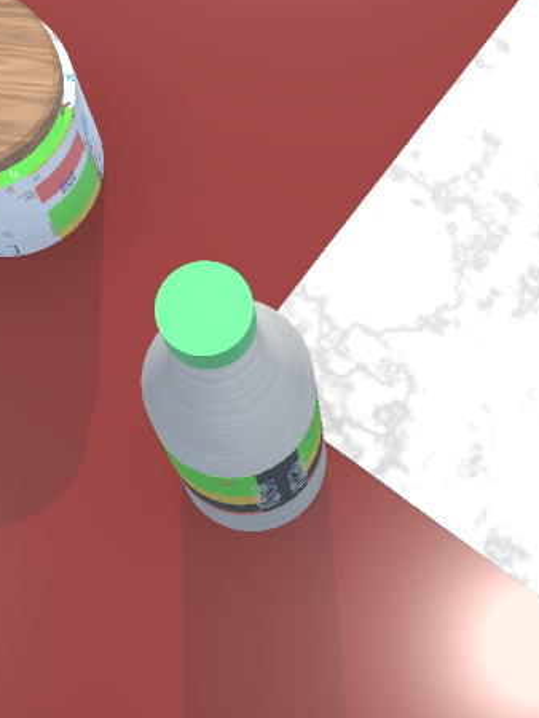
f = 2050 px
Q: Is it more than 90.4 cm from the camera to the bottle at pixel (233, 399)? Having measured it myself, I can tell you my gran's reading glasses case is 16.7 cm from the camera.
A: nope
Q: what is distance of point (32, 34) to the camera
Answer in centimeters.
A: Roughly 78.3 cm.
